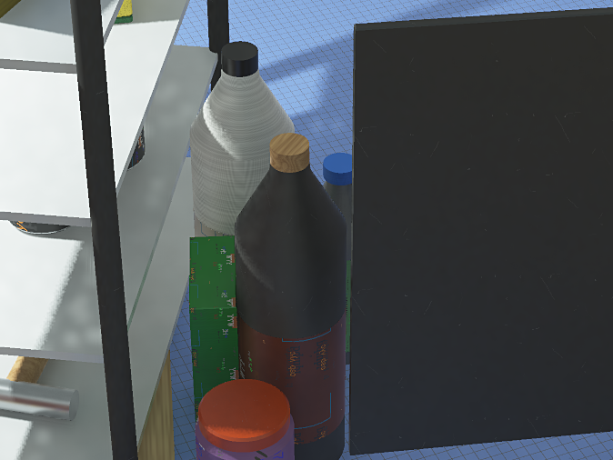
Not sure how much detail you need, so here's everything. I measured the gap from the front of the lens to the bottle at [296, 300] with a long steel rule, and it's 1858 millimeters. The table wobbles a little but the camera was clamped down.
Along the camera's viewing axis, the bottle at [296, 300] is 1858 millimeters out.
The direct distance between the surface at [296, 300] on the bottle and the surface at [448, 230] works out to 264 millimeters.
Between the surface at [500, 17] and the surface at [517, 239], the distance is 233 millimeters.
